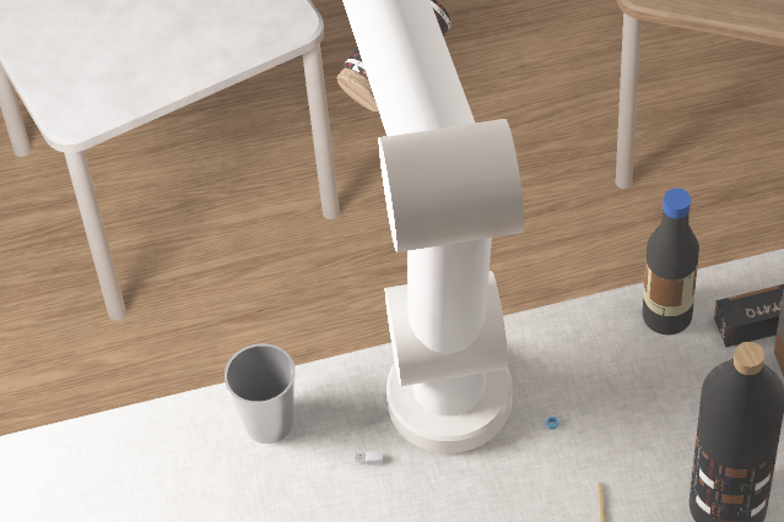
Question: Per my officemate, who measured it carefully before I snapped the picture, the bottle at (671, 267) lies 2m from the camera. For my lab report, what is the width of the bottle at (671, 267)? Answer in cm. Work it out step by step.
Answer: Depth = 200.0 cm (your figure)
Edges: (645, 259), (697, 263)
Span in pixels = √((697 − 645)² + (263 − 259)²) = 52 px
Focal length ≈ 2200 px
True span = depth × span in pixels / focal length = 200.0 × 52 / 2200 = 4.7 cm
